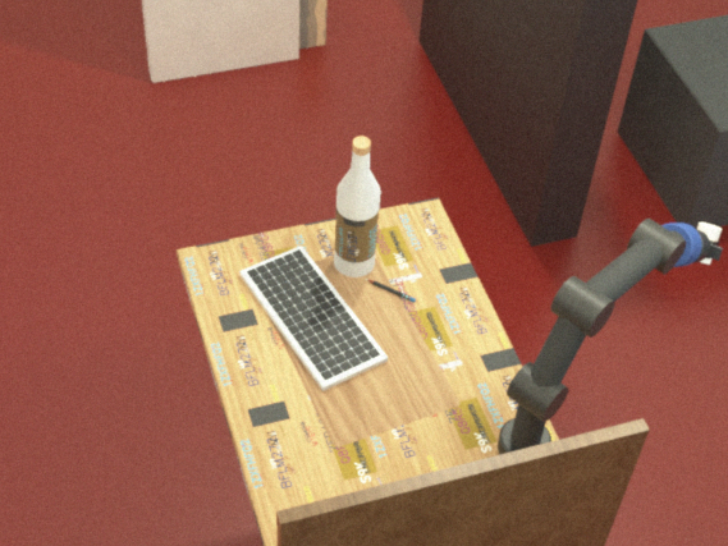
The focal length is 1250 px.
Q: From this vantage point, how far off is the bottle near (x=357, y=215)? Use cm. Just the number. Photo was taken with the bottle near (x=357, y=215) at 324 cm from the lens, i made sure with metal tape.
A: 324
